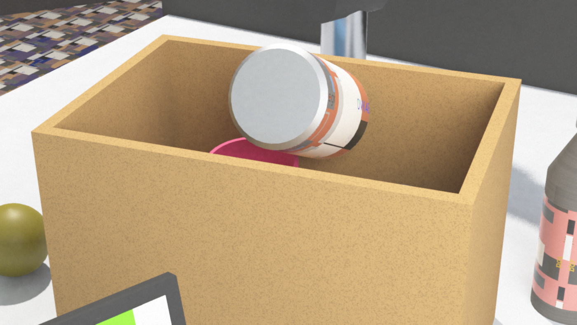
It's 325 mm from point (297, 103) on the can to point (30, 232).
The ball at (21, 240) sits 865 mm from the camera.
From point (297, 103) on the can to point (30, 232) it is 325 mm.
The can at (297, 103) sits 670 mm from the camera.
